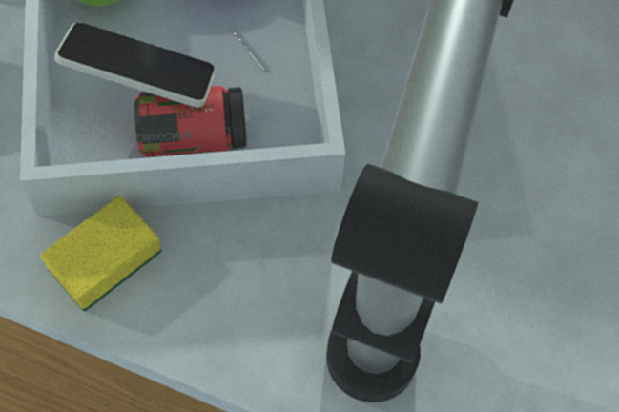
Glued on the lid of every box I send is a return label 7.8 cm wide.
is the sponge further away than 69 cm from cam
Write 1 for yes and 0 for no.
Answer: 1
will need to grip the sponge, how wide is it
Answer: around 6.7 cm
